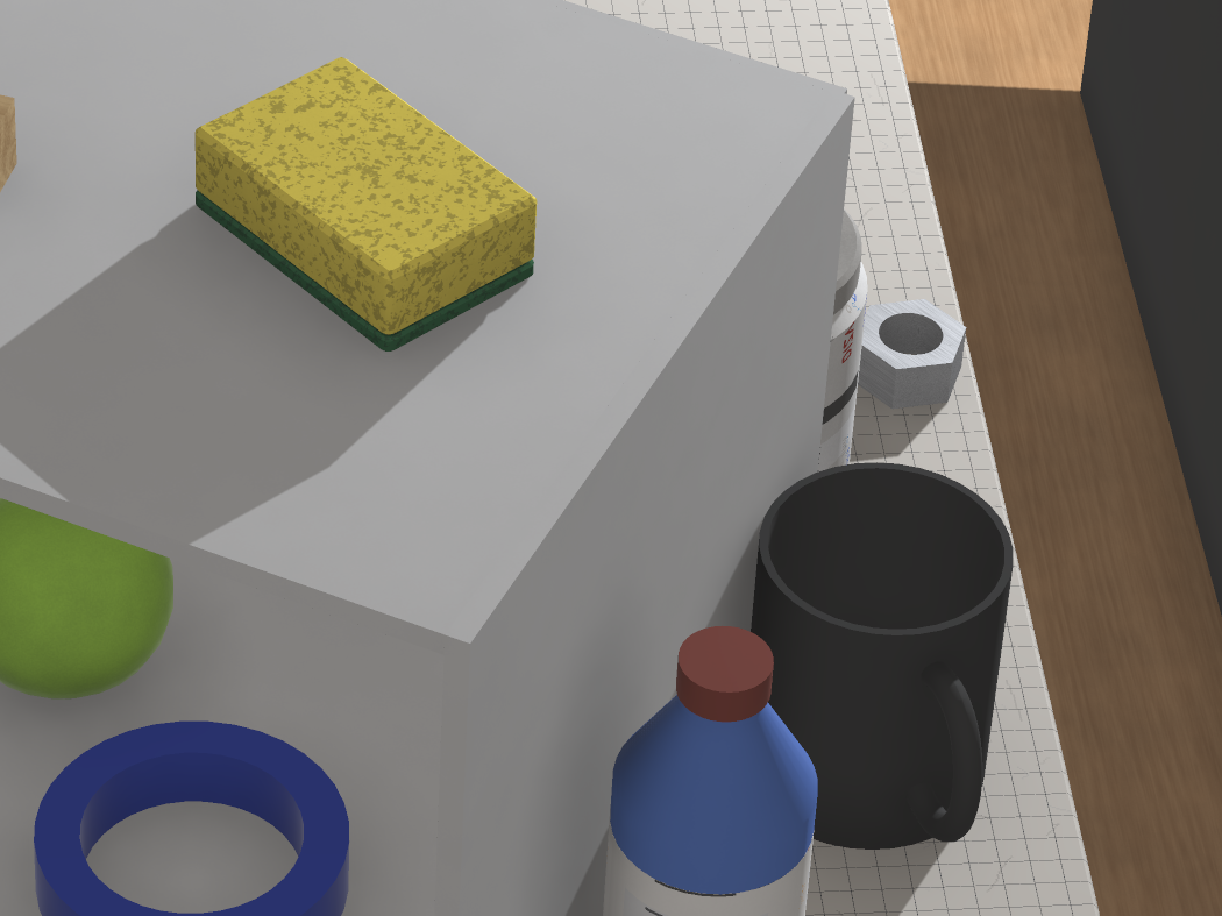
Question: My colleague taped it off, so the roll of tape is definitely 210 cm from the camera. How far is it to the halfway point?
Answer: 105 cm

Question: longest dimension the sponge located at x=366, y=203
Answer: 12 cm

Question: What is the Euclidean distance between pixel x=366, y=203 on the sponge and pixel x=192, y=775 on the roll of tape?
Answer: 31 cm

